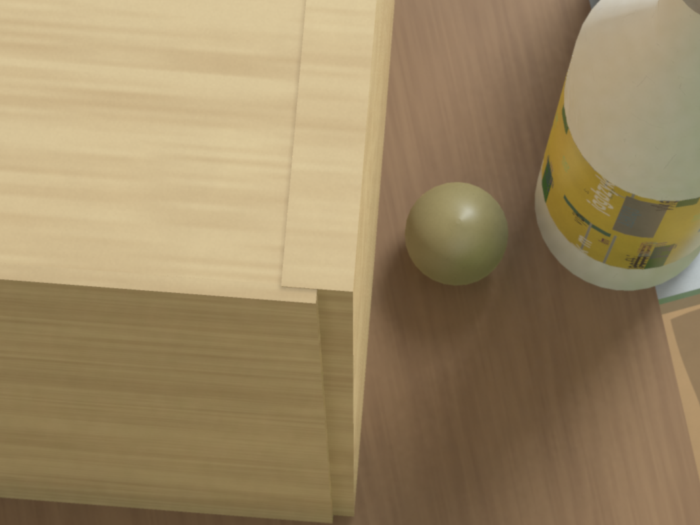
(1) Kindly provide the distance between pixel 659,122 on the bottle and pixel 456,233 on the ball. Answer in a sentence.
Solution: Measured point to point, pixel 659,122 on the bottle and pixel 456,233 on the ball are 0.178 m apart.
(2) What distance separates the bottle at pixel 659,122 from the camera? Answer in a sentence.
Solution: The z-distance from the camera to the bottle at pixel 659,122 is 0.828 m.
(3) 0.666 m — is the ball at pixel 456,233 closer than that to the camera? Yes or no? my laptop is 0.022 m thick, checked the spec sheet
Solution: no
